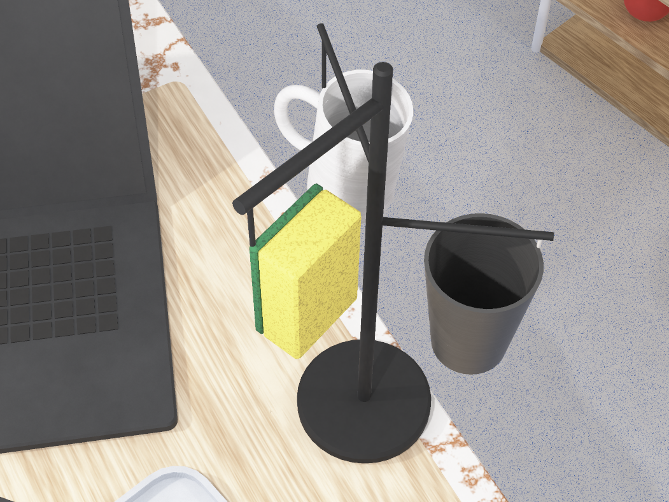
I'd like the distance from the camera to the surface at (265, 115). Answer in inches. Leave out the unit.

84.8

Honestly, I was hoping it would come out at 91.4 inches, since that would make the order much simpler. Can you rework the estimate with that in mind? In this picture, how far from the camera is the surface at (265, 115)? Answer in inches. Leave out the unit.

84.8

